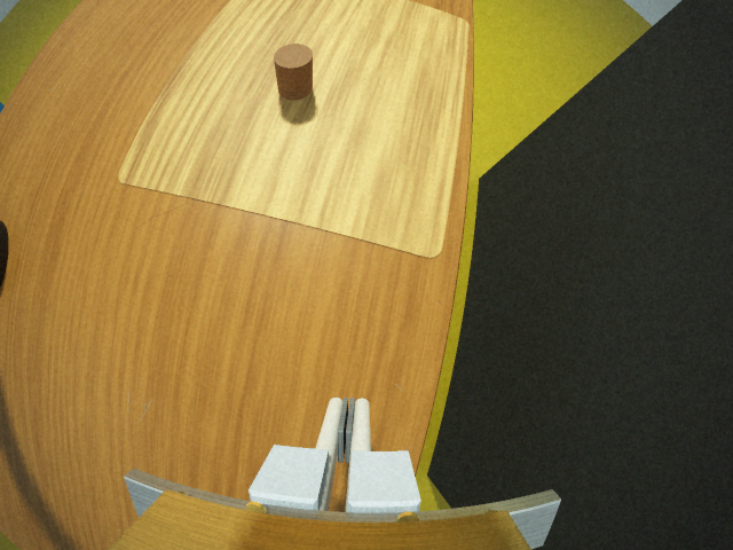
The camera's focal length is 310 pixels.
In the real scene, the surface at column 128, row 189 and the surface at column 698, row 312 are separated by 25 in, point to point.
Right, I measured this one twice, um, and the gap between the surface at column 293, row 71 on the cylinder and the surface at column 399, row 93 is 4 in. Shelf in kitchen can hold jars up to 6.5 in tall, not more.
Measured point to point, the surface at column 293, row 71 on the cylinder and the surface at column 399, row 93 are 4 in apart.
